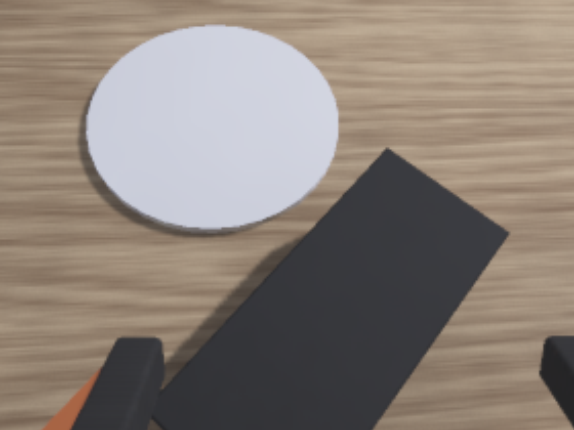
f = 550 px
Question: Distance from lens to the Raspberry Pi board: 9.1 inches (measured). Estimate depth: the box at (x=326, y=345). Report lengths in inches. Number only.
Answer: 5.8

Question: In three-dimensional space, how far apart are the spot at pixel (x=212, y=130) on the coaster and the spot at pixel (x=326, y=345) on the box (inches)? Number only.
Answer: 4.2

